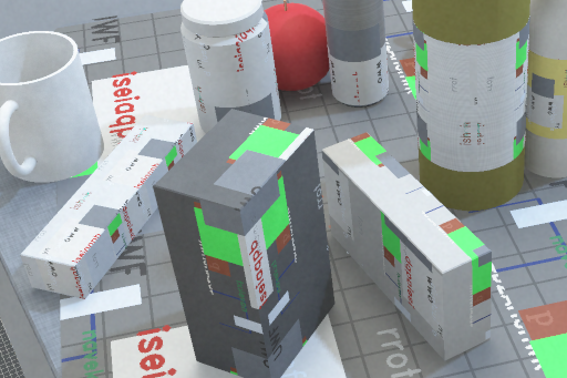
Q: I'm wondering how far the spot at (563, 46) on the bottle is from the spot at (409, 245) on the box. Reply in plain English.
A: Roughly 8.4 inches.
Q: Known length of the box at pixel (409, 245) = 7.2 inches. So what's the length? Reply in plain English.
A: 7.2 inches.
